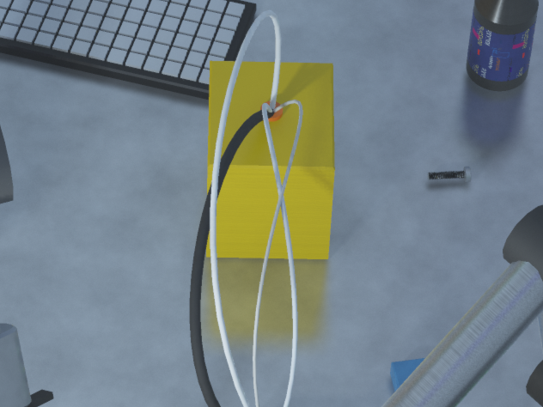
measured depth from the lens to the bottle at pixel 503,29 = 8.4ft
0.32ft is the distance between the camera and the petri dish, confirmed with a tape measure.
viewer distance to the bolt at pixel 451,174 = 8.4ft
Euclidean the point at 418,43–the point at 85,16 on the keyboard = 1.1ft
